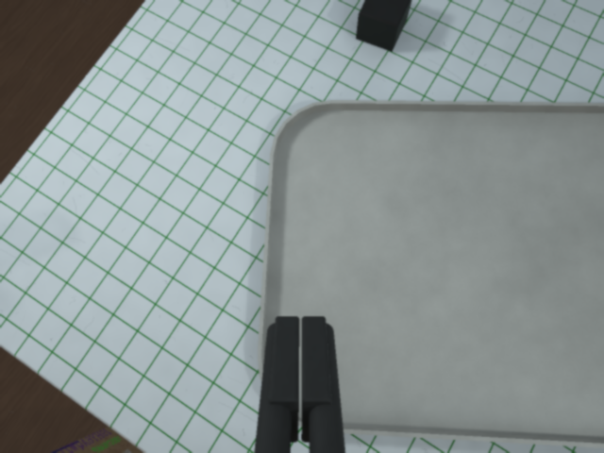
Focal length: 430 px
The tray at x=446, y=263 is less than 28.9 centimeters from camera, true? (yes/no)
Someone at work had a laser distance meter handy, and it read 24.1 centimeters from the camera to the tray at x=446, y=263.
Yes

